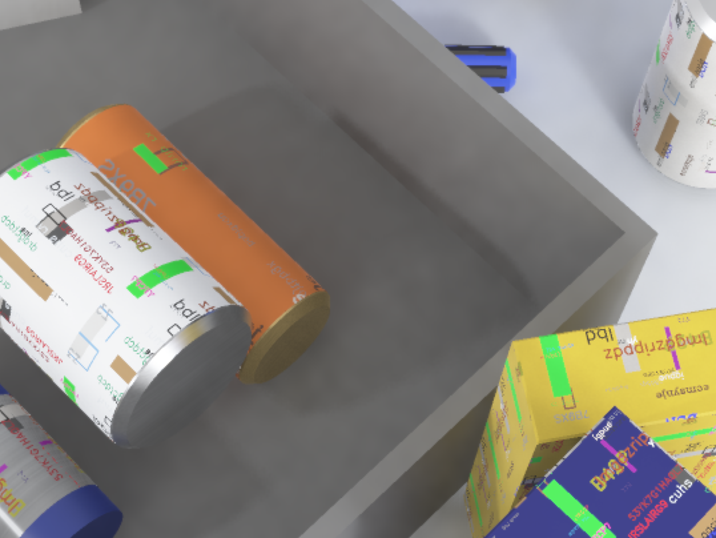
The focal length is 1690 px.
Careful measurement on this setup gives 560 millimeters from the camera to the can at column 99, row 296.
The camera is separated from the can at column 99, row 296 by 560 millimeters.
